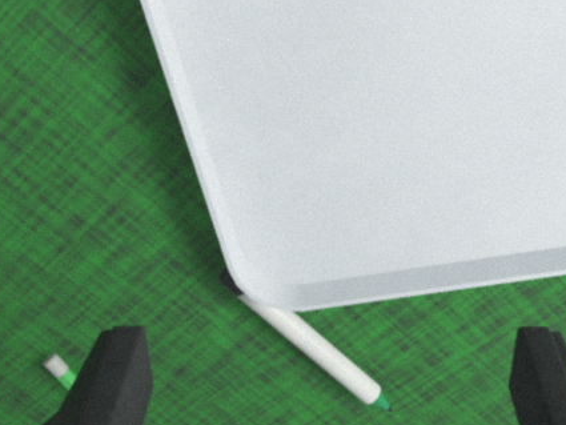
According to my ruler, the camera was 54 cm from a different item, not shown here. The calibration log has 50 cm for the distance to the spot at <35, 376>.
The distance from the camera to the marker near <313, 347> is 44.9 cm.
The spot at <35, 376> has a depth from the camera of 50 cm.
